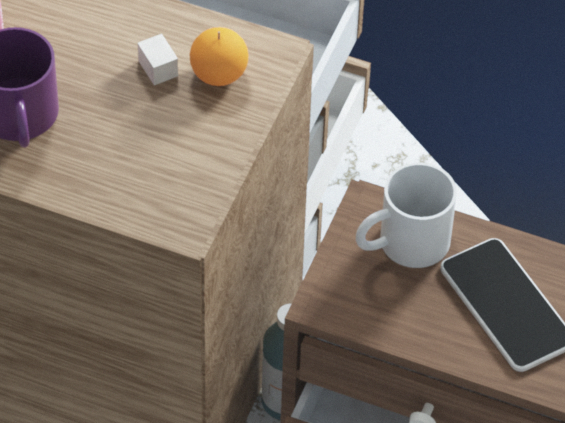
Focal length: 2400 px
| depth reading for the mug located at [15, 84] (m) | 2.51 |
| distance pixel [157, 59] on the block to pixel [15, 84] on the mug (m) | 0.15 |
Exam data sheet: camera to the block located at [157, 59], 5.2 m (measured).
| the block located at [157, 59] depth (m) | 5.2 |
